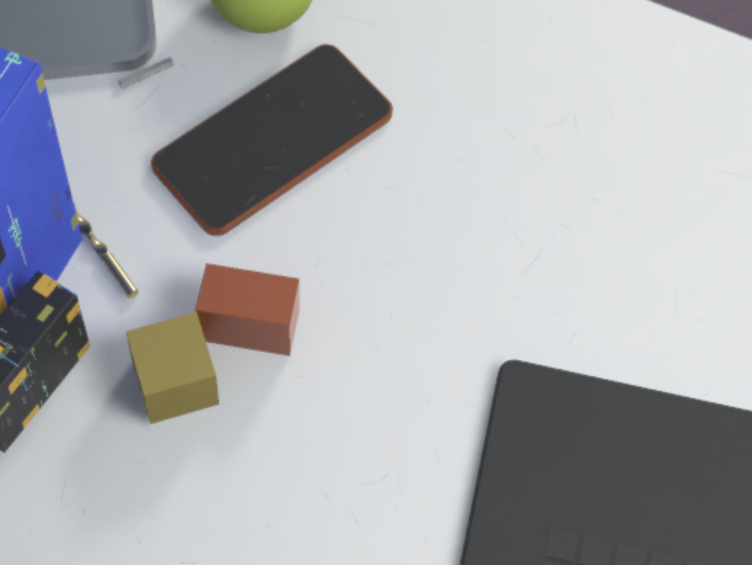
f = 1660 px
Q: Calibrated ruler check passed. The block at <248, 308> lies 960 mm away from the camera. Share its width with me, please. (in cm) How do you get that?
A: Distance = 96.0 cm, as given
Edges: (198, 301), (297, 317)
Size in the image = sqrt((297 - 198)**2 + (317 - 301)**2) = 100 px
Real size = distance * size in the image / focal length = 96.0 * 100 / 1660 = 5.8 cm
